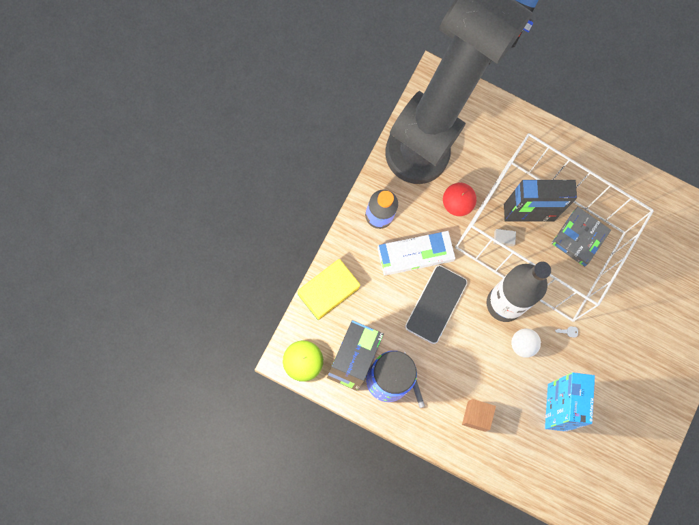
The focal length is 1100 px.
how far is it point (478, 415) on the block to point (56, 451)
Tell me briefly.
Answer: About 1.17 meters apart.
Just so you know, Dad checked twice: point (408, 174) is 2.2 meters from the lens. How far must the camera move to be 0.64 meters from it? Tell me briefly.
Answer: That comes to 1.56 meters.
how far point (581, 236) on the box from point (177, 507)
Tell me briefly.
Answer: It comes to 1.22 meters.
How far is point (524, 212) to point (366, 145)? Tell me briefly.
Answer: It comes to 0.88 meters.
